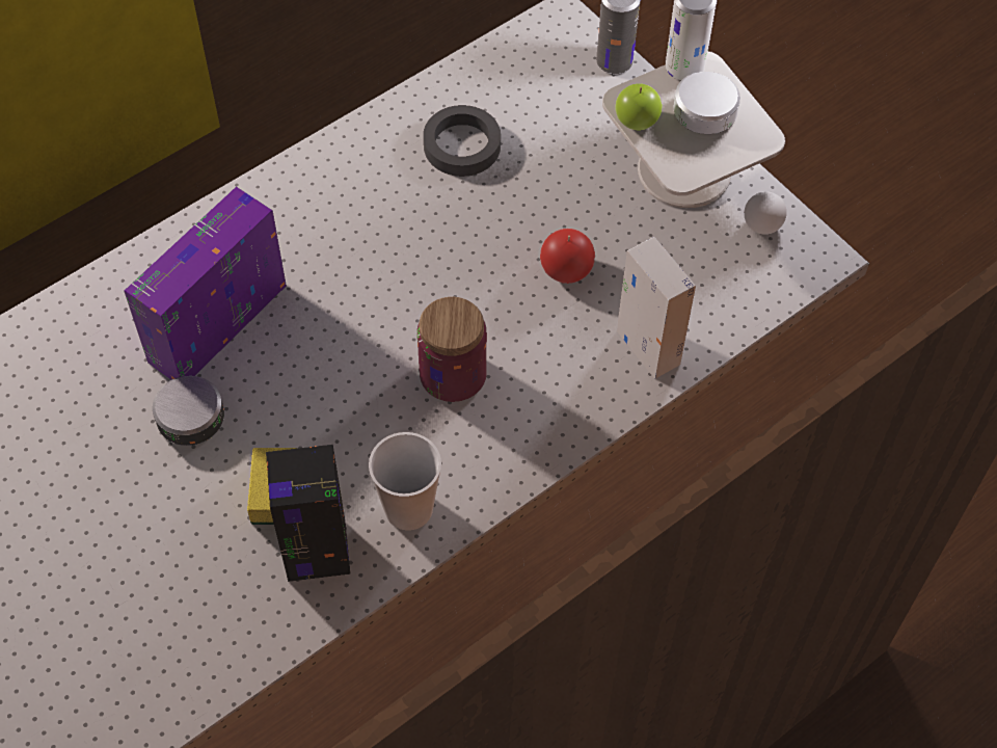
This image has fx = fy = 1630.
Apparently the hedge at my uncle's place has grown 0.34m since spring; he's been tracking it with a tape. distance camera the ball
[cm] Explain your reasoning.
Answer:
Physical size ≈ 5.6 cm
Edges: (750, 228), (780, 197)
Size in the image = sqrt((780 - 750)^2 + (228 - 197)^2) = 43 px
Distance from the camera = focal length * physical size / size in the image = 1630 * 5.6 / 43 = 212.3 cm
